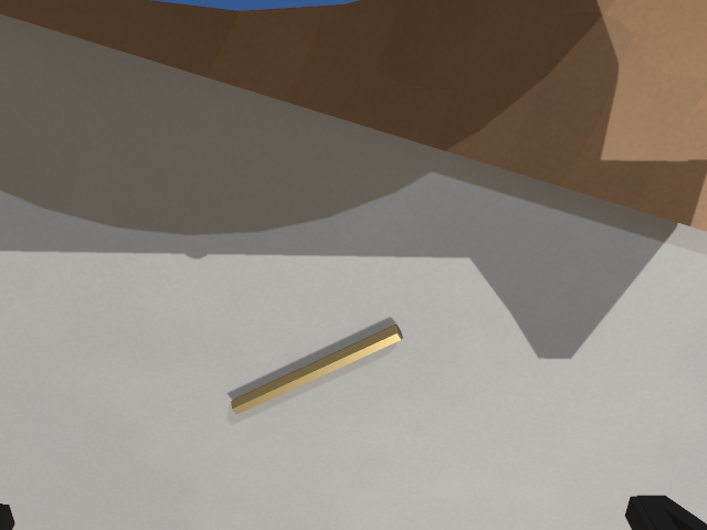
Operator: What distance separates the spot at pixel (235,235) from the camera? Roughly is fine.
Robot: 12 cm.
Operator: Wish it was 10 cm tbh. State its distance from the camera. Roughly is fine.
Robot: 12 cm.
